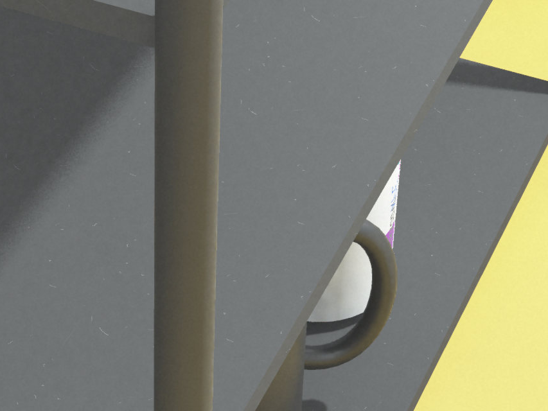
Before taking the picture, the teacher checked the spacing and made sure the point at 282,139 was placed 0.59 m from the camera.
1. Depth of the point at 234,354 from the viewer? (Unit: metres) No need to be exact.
approximately 0.53 m
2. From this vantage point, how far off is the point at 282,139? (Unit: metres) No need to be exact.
0.59 m
